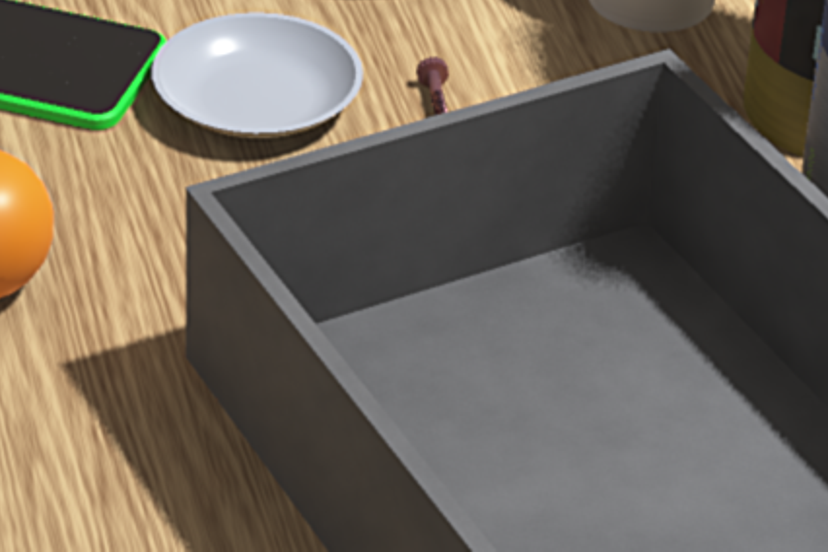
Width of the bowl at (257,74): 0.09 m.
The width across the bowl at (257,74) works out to 0.09 m.
